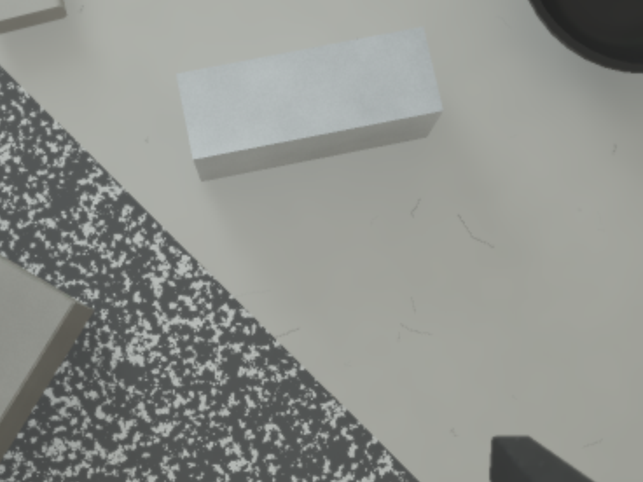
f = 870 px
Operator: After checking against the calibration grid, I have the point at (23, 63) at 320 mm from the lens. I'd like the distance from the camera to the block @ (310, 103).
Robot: 290 mm
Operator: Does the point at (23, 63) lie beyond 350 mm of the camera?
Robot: No
